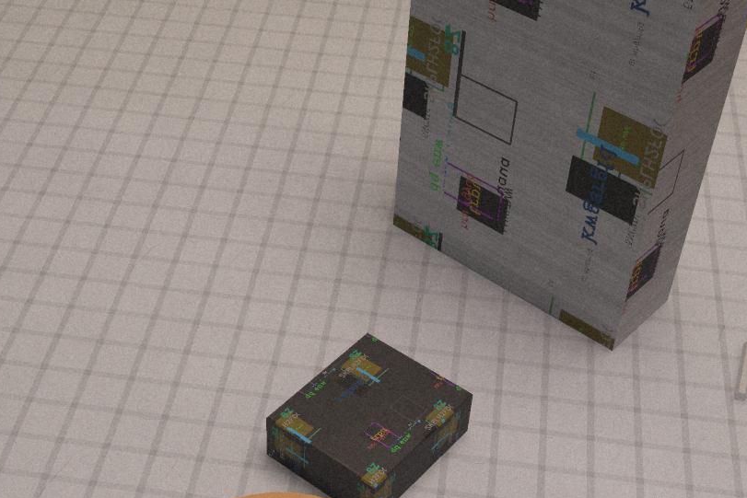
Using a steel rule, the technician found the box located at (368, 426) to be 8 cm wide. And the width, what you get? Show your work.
Real span: about 8.0 cm, as given
Answer: 8.0 cm
